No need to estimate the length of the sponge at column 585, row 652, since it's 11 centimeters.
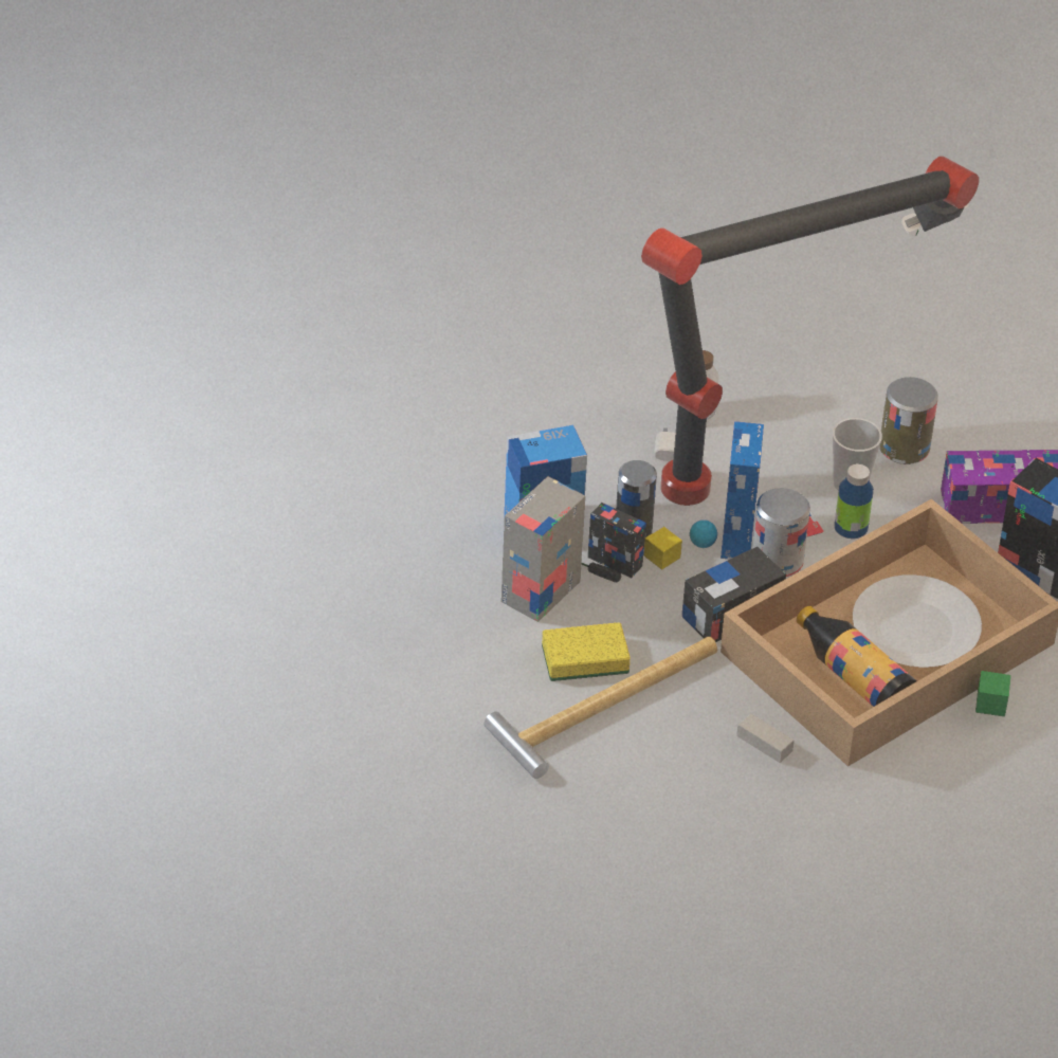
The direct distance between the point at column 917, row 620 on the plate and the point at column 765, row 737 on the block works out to 32 centimeters.
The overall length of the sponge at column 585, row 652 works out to 11 centimeters.
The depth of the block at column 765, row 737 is 442 centimeters.
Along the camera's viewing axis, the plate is 461 centimeters out.
